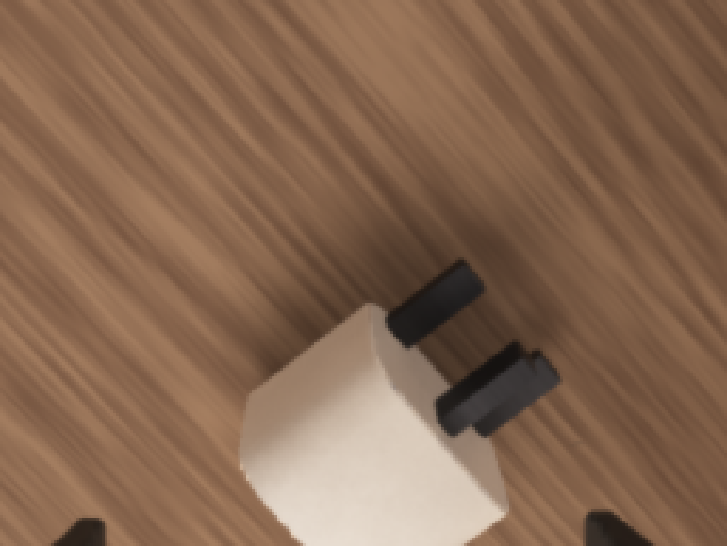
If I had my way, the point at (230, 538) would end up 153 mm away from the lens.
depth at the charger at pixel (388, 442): 197 mm
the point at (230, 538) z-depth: 241 mm
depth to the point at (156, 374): 230 mm
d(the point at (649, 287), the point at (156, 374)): 92 mm
